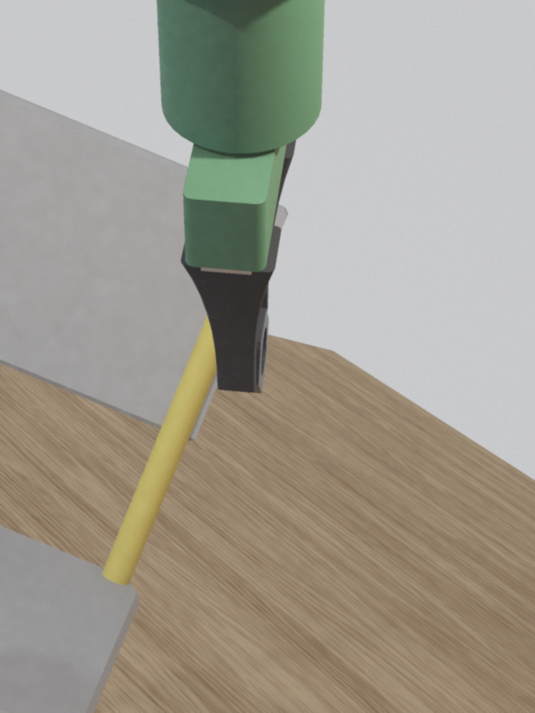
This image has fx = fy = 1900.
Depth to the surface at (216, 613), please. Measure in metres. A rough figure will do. 3.3
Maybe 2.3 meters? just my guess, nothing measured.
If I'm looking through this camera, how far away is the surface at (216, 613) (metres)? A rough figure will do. 3.3
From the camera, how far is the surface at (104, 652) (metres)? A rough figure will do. 1.6
